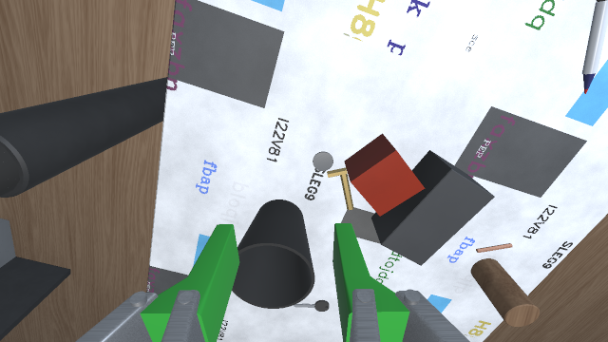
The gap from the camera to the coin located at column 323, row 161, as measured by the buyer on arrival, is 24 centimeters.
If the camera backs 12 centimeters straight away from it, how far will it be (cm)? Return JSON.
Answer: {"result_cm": 36}
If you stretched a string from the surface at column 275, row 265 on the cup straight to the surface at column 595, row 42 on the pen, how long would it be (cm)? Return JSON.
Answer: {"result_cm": 30.2}
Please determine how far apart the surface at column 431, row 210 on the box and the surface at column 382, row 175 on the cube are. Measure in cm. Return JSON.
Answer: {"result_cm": 5.3}
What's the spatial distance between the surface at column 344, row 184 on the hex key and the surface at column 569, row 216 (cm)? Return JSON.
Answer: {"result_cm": 22.7}
